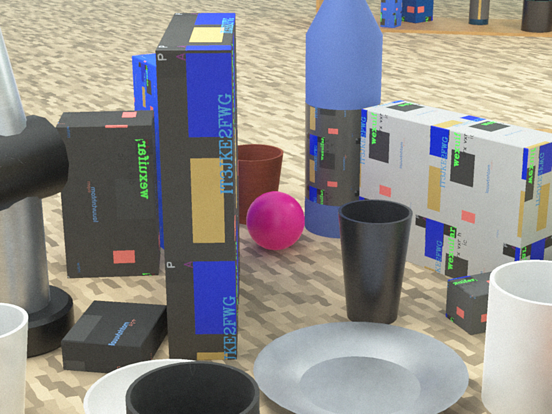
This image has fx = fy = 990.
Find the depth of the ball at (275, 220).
109.8 cm

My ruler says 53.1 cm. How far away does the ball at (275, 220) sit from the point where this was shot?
53.1 cm

